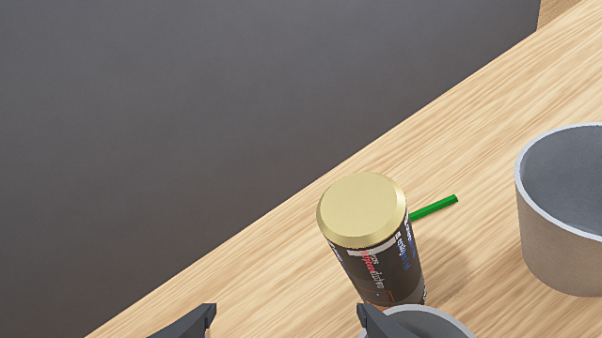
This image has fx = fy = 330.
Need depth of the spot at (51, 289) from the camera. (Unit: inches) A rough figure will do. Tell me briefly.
25 in from the camera.
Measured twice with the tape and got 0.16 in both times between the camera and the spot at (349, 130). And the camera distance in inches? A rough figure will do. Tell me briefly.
That 0.16 in doesn't fit this picture. I'd estimate 30 in.
